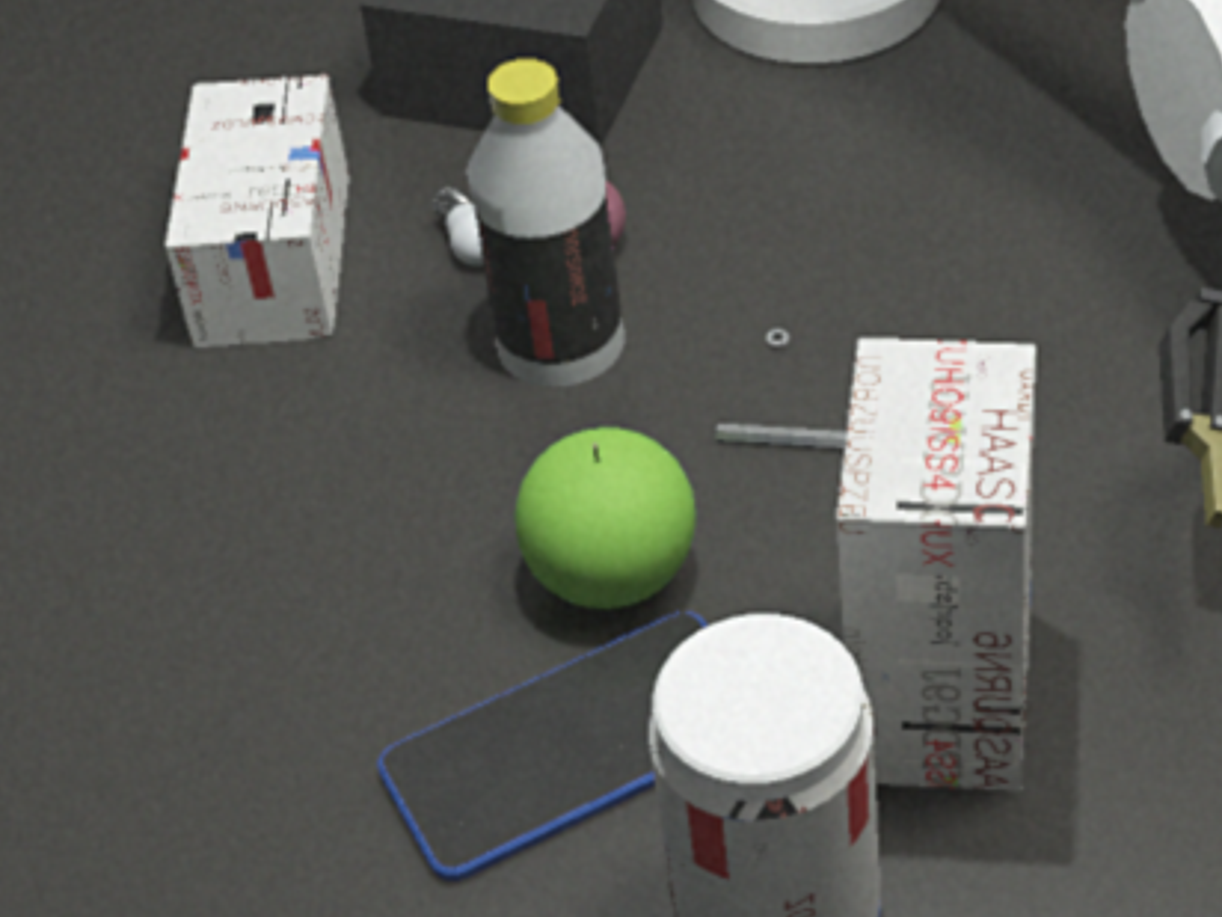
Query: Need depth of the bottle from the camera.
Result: Roughly 1208 mm
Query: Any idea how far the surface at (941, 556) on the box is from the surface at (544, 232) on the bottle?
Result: Roughly 301 mm
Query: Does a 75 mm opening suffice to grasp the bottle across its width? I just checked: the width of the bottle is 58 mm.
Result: Yes
